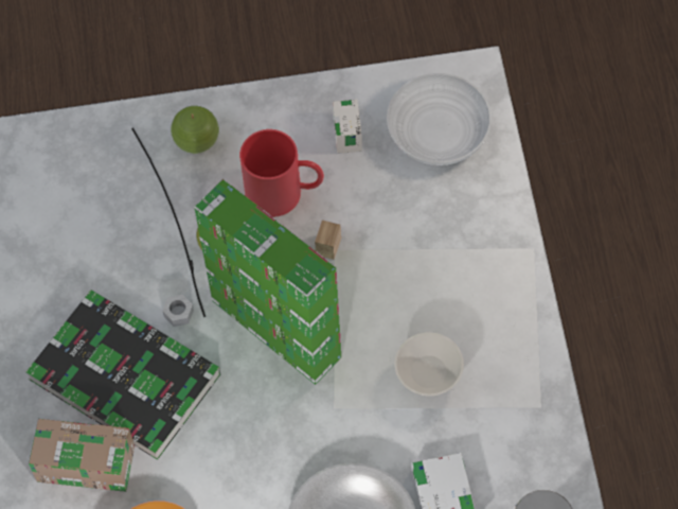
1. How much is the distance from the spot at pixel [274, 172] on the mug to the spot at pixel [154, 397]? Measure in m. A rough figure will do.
Approximately 0.4 m.
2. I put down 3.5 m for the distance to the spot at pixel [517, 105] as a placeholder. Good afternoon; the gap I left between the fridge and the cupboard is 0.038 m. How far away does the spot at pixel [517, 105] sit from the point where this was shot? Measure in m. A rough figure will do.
About 3.8 m.
